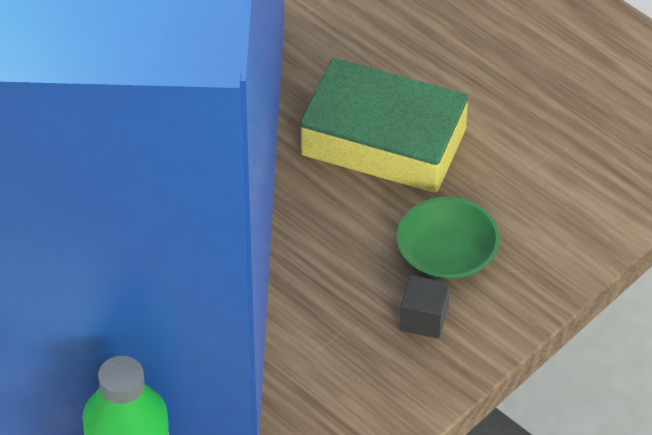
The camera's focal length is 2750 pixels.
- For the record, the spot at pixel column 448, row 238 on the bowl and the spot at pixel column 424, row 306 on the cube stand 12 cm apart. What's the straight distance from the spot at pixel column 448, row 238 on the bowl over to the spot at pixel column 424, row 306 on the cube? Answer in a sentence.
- The segment joining the spot at pixel column 448, row 238 on the bowl and the spot at pixel column 424, row 306 on the cube has a length of 12 cm.
